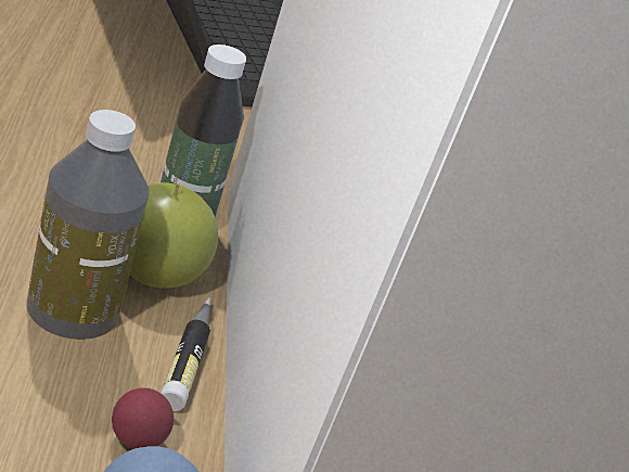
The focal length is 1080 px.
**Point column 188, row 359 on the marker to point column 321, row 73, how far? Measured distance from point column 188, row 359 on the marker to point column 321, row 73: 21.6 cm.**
21.6 cm

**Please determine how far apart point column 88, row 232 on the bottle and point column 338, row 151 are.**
Roughly 20.9 cm

